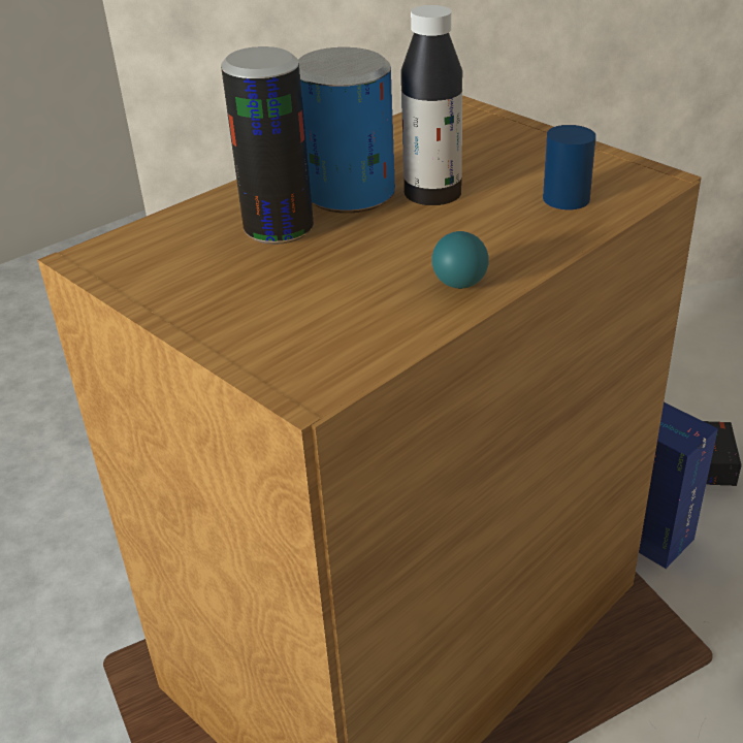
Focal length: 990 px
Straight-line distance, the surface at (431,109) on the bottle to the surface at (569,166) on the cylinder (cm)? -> Estimated: 11.5 centimeters.
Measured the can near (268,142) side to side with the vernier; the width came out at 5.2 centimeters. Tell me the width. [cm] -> 5.2 centimeters, going by the figure you gave.
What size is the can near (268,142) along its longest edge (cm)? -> 13.9 centimeters.
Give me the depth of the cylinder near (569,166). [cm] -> It's 77.5 centimeters away.
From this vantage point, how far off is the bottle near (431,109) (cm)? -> 75.1 centimeters.
